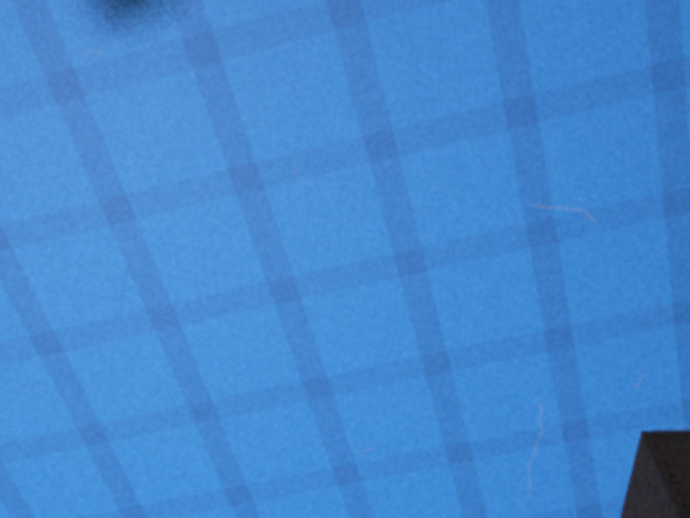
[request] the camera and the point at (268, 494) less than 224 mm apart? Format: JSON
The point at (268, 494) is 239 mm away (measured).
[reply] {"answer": false}
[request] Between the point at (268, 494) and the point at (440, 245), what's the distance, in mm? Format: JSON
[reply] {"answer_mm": 81}
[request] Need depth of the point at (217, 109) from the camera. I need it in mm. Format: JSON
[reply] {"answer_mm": 186}
